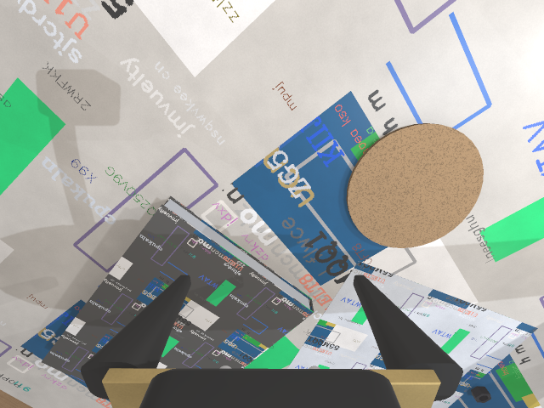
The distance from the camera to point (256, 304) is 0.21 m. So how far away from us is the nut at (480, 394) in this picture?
The depth of the nut at (480, 394) is 0.264 m.
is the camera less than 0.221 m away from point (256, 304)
yes
